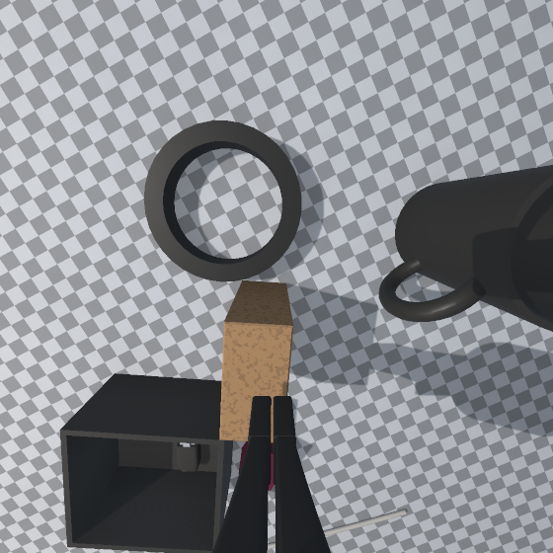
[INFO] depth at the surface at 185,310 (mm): 243
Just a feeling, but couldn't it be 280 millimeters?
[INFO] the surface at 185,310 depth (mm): 243
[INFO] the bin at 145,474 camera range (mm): 260
